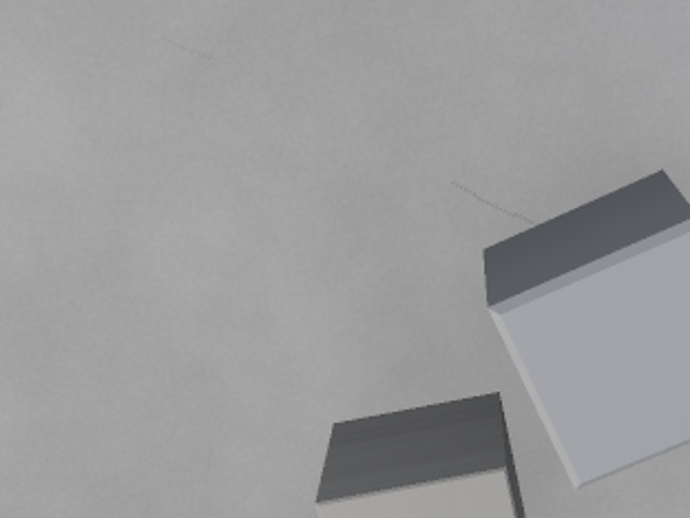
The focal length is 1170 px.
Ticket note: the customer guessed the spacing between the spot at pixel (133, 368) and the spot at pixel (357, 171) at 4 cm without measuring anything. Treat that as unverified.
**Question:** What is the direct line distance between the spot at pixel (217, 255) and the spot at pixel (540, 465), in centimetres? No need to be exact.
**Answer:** About 7 cm, straight-line.

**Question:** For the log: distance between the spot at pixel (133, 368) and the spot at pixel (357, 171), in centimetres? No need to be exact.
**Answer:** Estimated: 6 cm.

